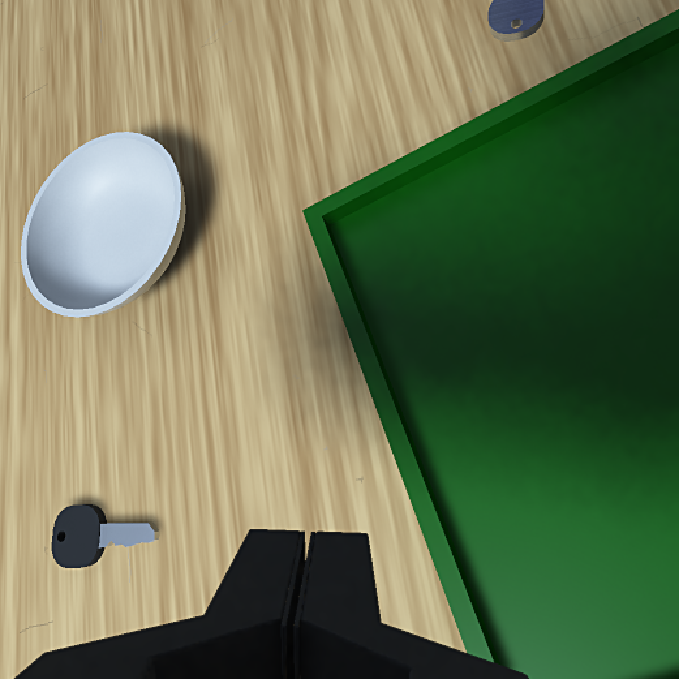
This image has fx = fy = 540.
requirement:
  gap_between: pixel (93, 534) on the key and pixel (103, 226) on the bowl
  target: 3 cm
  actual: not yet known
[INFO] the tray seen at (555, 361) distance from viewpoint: 16 cm
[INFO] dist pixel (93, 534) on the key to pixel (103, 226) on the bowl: 13 cm
